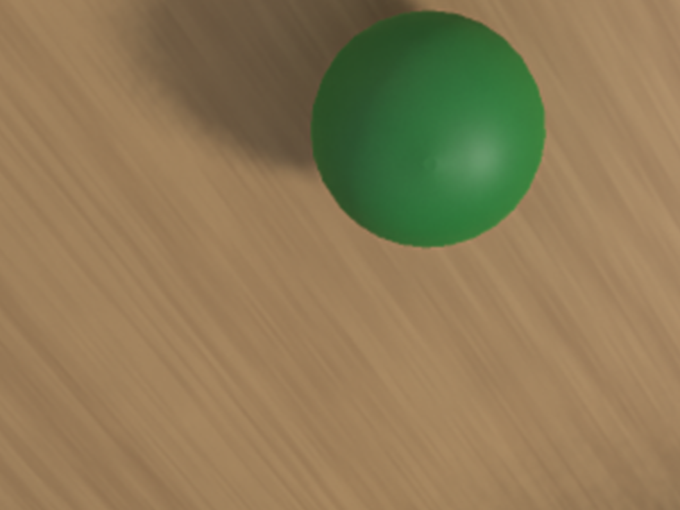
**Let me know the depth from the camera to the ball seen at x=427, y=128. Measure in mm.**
approx. 260 millimeters

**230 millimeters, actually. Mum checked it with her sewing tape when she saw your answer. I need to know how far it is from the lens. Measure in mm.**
230 millimeters

